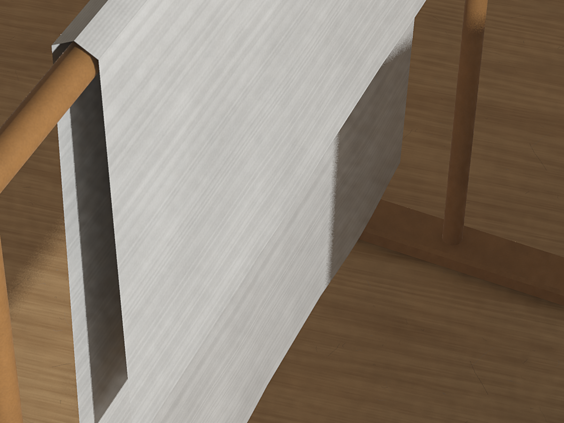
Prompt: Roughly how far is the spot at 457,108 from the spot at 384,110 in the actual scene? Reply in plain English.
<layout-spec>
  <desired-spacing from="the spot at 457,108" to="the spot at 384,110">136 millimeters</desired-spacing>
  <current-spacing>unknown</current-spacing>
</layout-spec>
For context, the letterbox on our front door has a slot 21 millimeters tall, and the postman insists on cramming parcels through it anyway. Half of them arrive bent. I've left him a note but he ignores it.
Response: Somewhere around 116 millimeters.

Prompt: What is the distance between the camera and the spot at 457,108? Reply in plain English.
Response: Estimated at 1102 millimeters.

